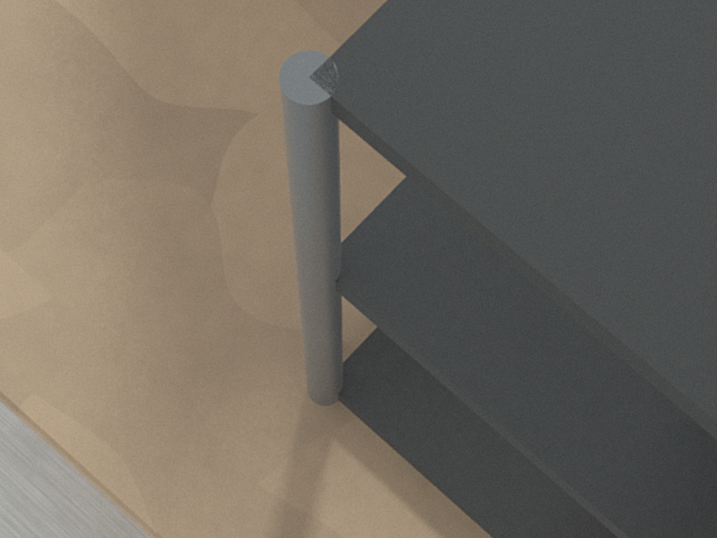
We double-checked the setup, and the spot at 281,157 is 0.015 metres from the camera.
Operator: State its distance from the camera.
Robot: Roughly 0.899 metres. The 0.015 metres figure must have the wrong number or unit.
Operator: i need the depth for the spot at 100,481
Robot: Somewhere near 0.846 metres.
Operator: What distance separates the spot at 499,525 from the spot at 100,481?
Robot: Around 0.191 metres, point to point.
